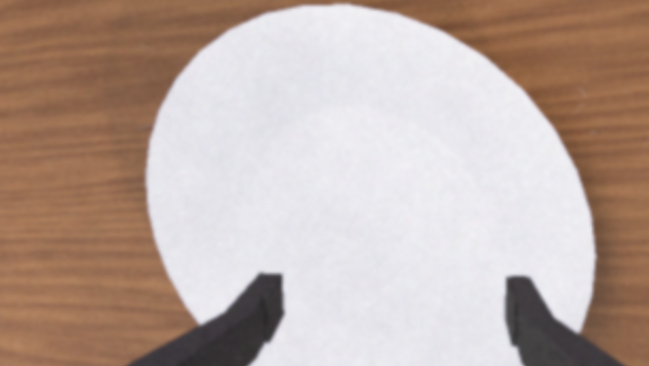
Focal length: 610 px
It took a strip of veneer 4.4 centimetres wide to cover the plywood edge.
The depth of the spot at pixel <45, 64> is 33 centimetres.
